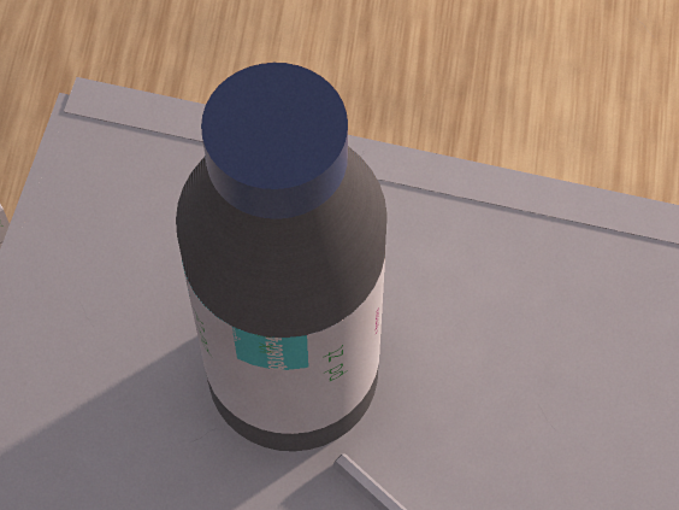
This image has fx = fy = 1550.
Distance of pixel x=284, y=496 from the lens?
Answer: ~424 millimetres.
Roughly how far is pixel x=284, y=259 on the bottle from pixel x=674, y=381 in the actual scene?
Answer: ~153 millimetres.
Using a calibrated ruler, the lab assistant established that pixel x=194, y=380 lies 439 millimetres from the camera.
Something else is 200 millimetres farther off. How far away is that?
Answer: 639 millimetres.
